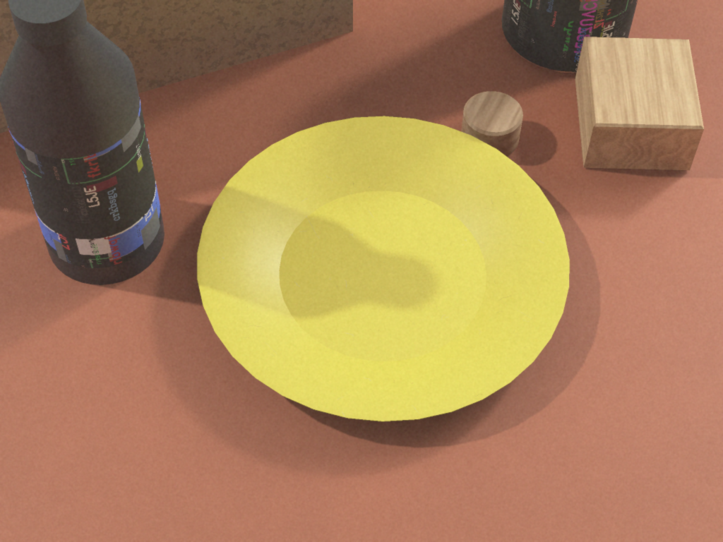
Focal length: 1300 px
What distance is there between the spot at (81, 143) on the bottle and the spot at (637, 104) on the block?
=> about 292 mm
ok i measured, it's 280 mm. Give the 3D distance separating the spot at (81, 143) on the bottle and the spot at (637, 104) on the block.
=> 280 mm
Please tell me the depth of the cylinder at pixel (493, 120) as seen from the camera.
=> about 661 mm
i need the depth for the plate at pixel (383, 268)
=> about 629 mm
